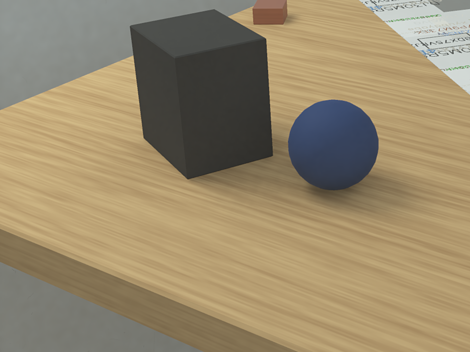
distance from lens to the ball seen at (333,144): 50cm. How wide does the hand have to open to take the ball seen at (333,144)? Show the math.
Depth = 50.0 cm (given)
Endpoints: (288, 144), (378, 144)
Apparent span = 378 - 288 = 90 px
Focal length: about 970 px
True span = depth * apparent span / focal length = 50.0 * 90 / 970 = 4.6 cm
